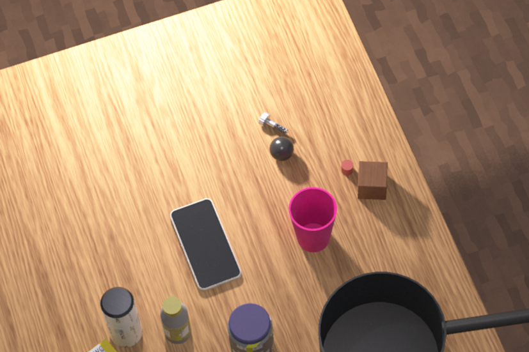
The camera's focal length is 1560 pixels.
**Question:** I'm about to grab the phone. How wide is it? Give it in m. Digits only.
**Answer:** 0.08

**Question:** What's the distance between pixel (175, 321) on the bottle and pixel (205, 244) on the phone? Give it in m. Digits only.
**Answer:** 0.19

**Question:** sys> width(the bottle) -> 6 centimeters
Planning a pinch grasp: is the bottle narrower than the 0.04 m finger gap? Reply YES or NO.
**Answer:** NO.

